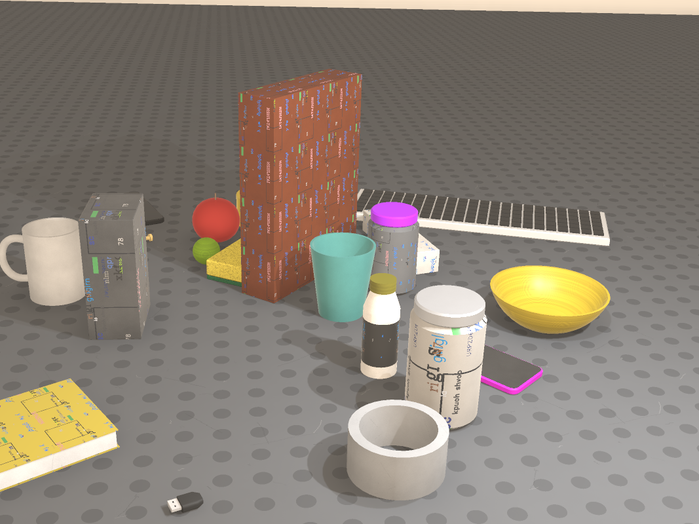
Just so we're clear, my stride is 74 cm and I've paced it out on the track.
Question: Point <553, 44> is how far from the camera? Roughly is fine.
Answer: 322 cm

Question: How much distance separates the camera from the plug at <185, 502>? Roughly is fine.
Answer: 79 cm

